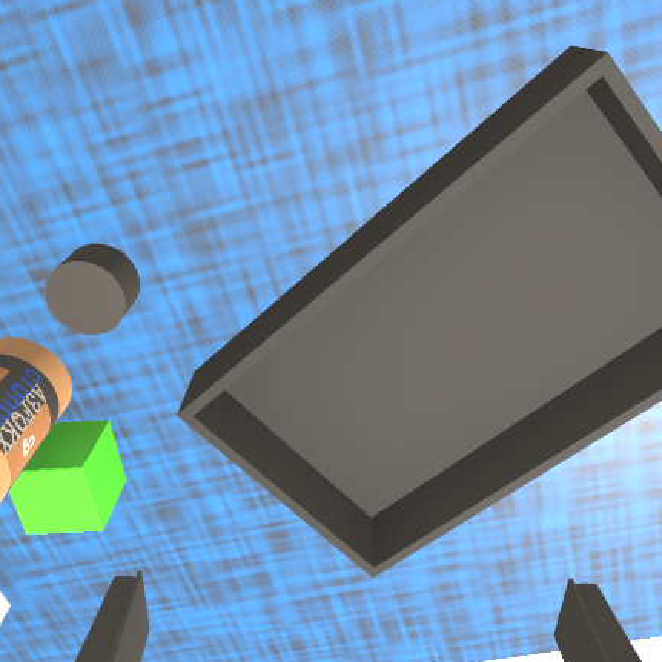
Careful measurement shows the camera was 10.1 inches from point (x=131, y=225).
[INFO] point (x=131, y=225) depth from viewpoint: 10.1 inches
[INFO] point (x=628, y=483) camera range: 12.2 inches
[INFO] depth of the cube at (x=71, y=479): 10.7 inches
